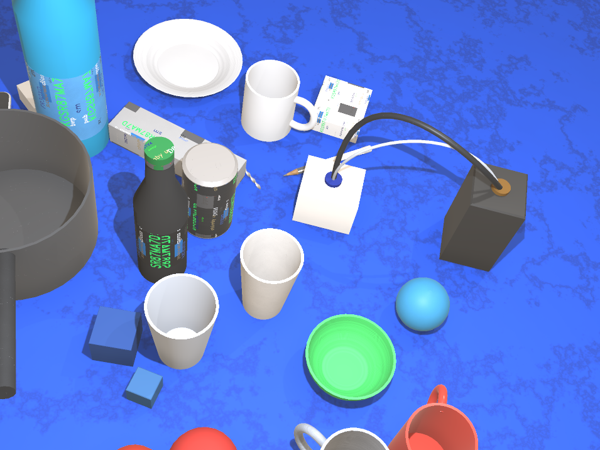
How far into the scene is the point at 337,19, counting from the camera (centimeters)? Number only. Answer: 125
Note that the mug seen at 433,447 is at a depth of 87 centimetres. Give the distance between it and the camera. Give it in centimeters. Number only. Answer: 87
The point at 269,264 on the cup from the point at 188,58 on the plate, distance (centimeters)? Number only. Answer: 40
